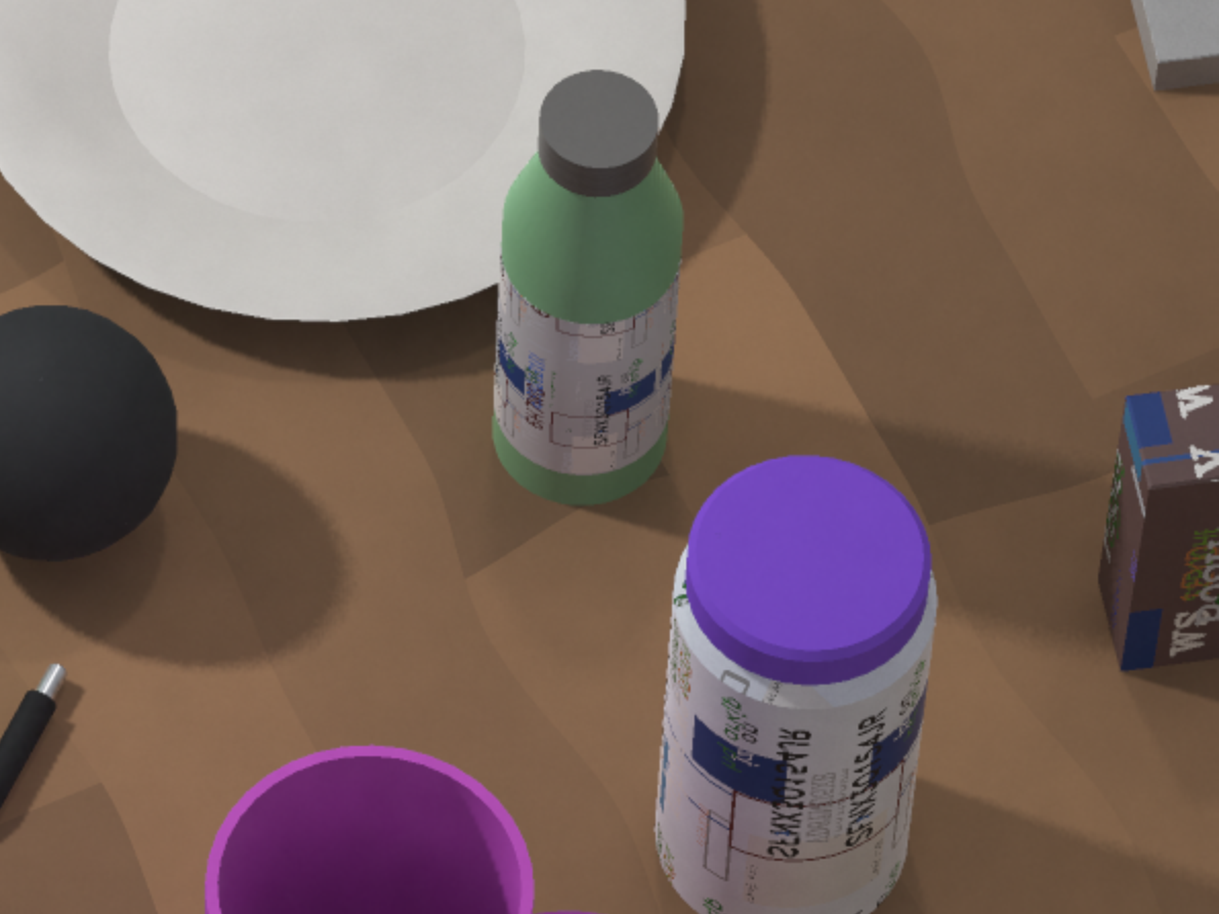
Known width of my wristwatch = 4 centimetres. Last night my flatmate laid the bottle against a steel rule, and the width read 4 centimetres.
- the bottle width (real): 4 centimetres
